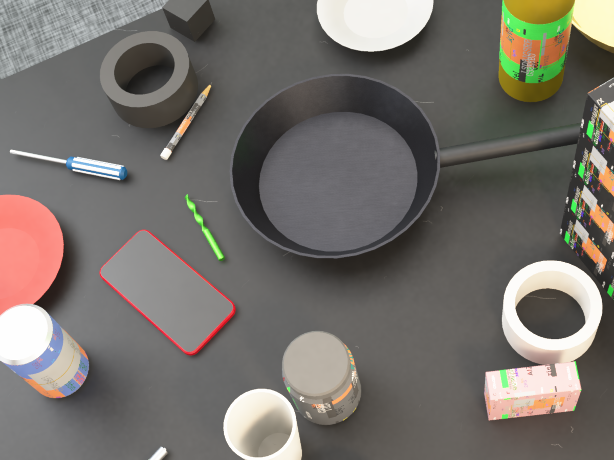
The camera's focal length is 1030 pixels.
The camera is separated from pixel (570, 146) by 118.7 cm.
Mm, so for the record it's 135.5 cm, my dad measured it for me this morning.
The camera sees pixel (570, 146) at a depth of 135.5 cm.
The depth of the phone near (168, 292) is 133 cm.
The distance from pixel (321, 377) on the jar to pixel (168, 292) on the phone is 28.4 cm.
